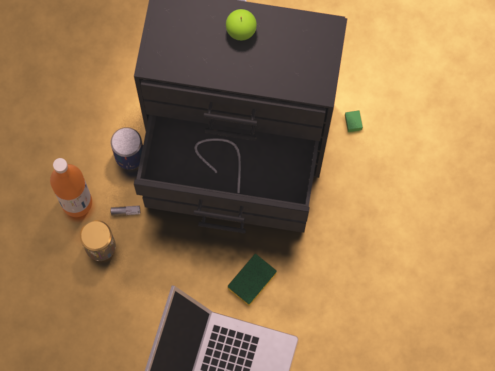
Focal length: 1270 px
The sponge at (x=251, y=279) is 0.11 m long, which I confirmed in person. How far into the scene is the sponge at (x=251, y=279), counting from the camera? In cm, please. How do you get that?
True size = 11.0 cm (from the question)
Edges: (237, 296), (266, 262)
Size in pixels = √((266 − 237)² + (296 − 262)²) = 45 px
Distance from the camera = focal length × true size ÷ size in pixels = 1270 × 11.0 ÷ 45 = 310.4 cm
